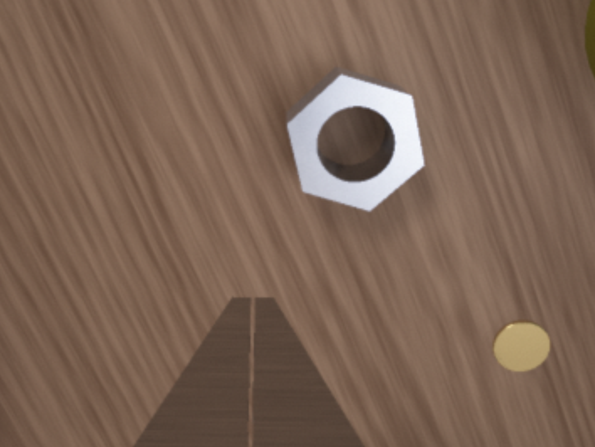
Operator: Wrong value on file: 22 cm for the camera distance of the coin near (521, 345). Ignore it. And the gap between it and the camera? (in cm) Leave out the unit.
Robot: 24.6
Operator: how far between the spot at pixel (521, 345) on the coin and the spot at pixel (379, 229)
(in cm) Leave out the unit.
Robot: 7
